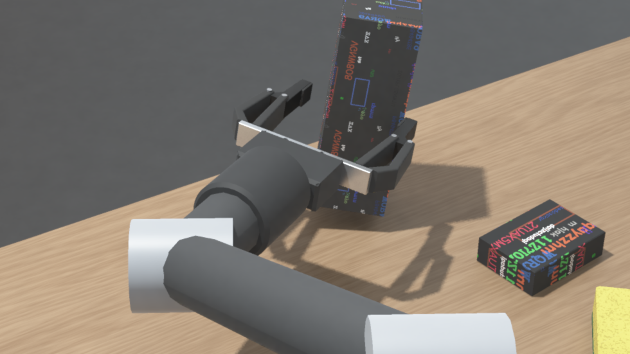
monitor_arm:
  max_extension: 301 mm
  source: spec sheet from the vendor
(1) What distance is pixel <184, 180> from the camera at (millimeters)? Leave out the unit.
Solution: 2978
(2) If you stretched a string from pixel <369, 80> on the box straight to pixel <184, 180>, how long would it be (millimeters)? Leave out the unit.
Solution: 1744
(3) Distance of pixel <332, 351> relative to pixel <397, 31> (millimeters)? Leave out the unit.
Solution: 482
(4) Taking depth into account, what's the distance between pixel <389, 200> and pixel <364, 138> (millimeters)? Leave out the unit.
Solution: 114
